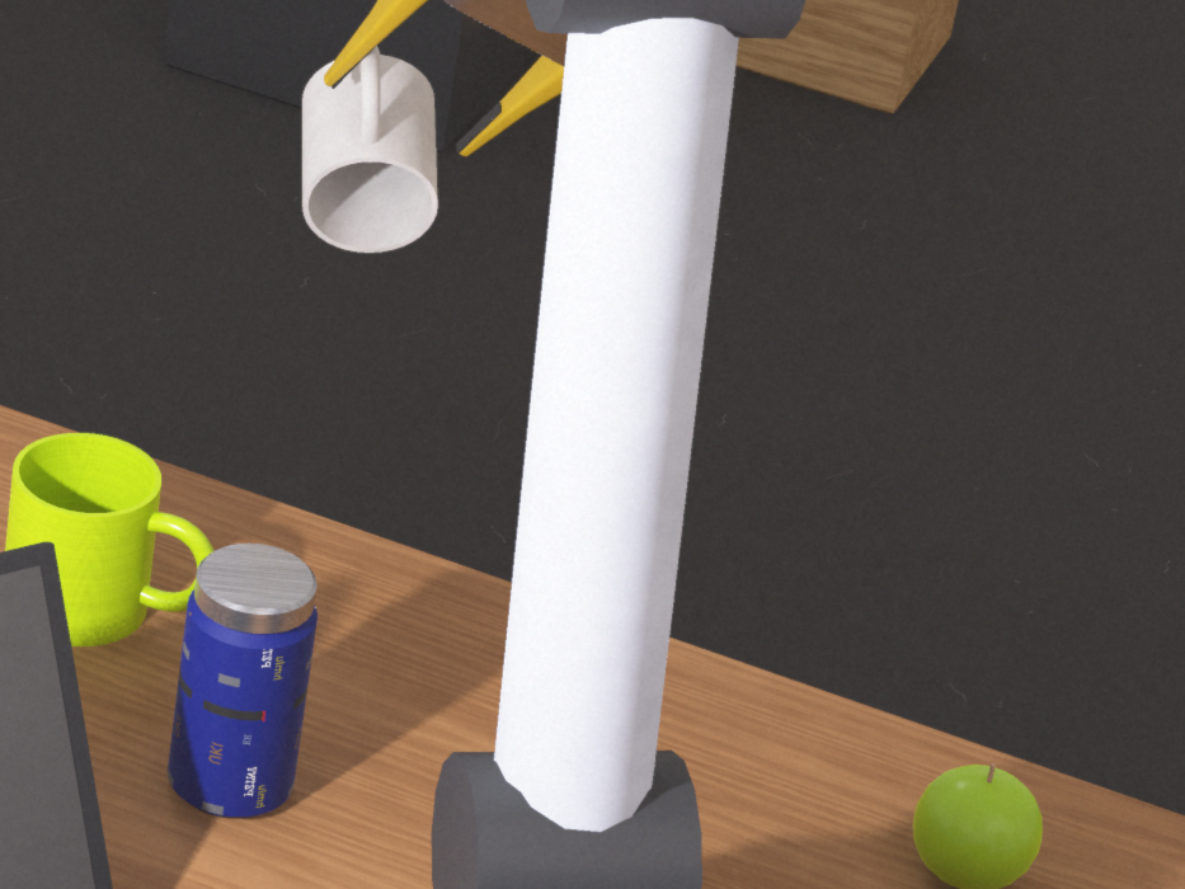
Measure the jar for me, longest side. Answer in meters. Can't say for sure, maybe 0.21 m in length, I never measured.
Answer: 0.13 m.
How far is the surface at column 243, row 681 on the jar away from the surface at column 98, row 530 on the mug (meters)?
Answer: 0.15 m.
